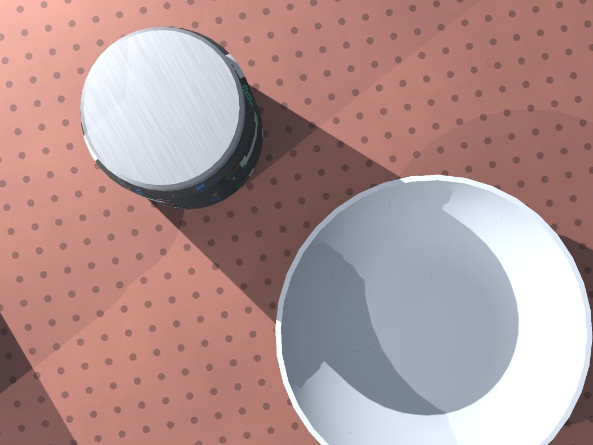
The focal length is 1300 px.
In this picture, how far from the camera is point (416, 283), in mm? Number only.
739
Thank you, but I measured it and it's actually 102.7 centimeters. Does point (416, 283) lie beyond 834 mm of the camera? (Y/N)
Y.
